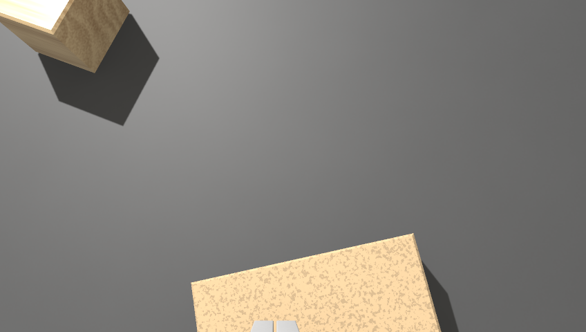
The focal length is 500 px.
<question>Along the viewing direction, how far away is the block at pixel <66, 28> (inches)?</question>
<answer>Approximately 8.1 inches.</answer>
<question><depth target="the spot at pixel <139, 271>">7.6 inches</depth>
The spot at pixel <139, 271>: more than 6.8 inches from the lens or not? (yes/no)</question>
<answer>Yes.</answer>
